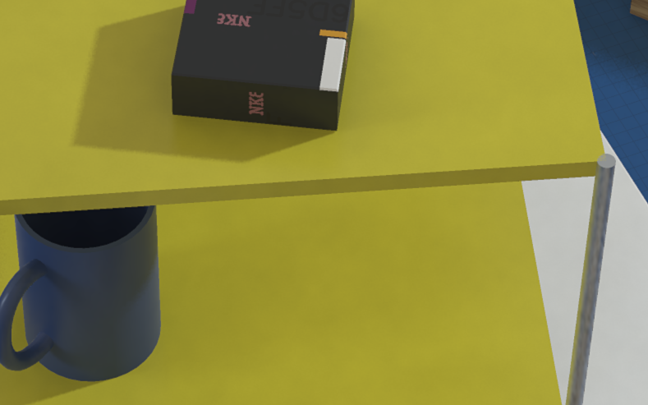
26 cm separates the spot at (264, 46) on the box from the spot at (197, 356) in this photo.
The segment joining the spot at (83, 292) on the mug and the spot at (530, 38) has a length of 27 cm.
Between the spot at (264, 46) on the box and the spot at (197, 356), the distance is 26 cm.
